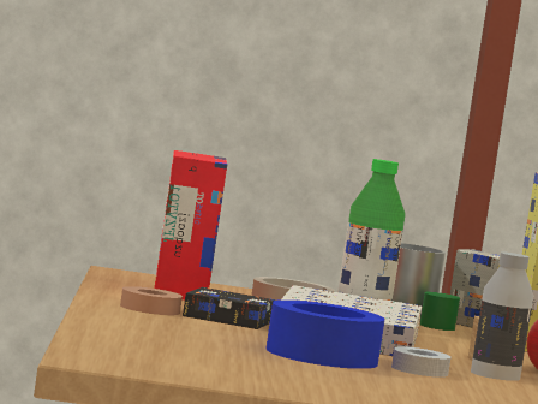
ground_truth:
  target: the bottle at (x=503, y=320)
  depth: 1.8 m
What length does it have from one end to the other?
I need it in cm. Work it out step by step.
Depth = 180.0 cm (your figure)
Endpoints: (494, 377), (515, 254)
Size in pixels = √((515 - 494)² + (377 - 254)²) = 125 px
Focal length ≈ 2440 px
Actual size = depth · size in pixels / focal length = 180.0 · 125 / 2440 = 9.2 cm
